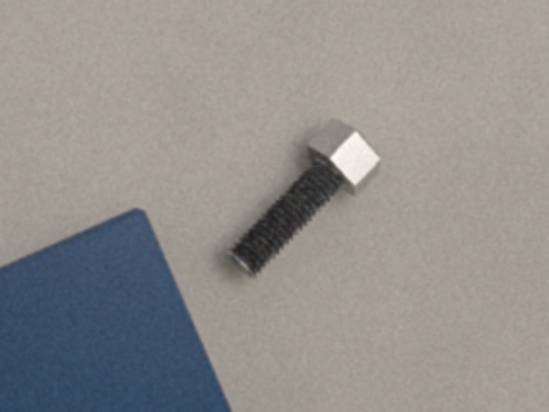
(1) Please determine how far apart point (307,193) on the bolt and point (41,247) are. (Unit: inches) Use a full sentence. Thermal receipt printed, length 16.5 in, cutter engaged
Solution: Taking depth into account, point (307,193) on the bolt and point (41,247) are 1.5 in apart.
